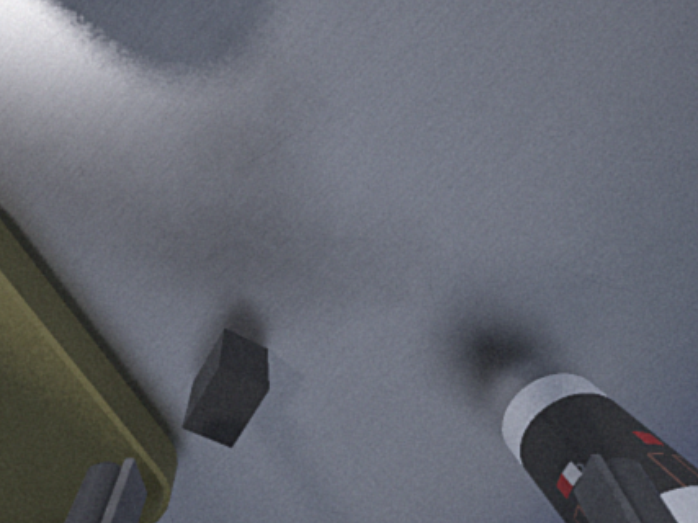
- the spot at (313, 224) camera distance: 17 cm
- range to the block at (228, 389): 15 cm
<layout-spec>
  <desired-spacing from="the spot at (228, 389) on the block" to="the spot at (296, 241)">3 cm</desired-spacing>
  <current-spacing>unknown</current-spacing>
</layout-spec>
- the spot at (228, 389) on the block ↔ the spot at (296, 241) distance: 6 cm
